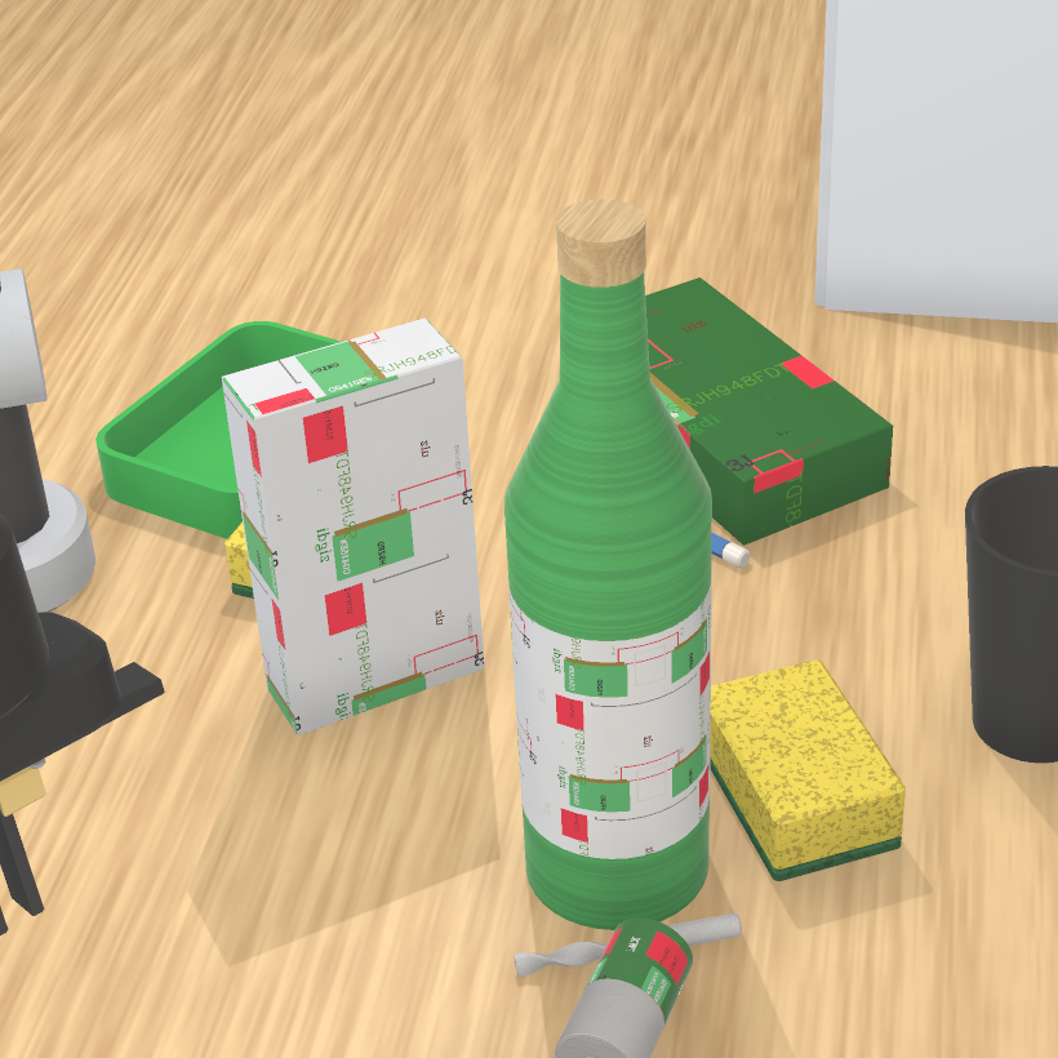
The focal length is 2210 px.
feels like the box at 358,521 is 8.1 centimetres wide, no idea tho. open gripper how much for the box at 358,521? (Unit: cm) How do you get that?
Distance from the camera: about 94.9 cm
Opposite edges: (247, 543), (473, 510)
Apparent span = sqrt((473 - 247)^2 + (543 - 510)^2) = 228 px
Physical span = distance from the camera * apparent span / focal length = 94.9 * 228 / 2210 = 9.8 cm
